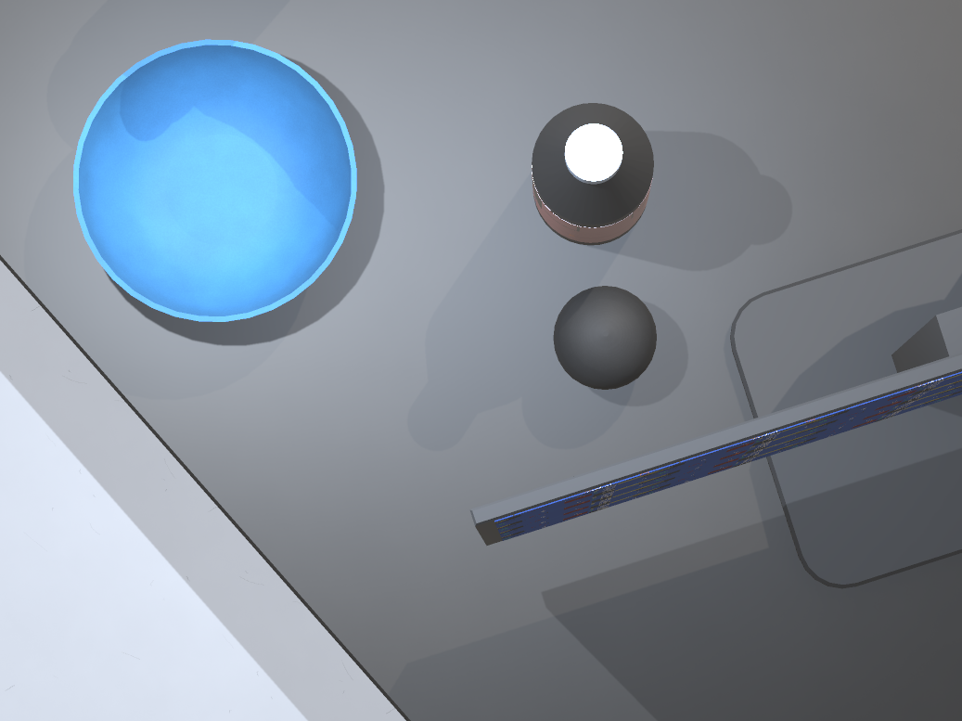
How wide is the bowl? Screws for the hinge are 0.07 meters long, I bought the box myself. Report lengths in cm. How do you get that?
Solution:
Distance from the camera ≈ 228.2 cm
Opposite edges: (73, 180), (355, 180)
Span in the image = 355 - 73 = 282 px
Focal length ≈ 4200 px
True span = distance from the camera * span in the image / focal length = 228.2 * 282 / 4200 = 15.3 cm
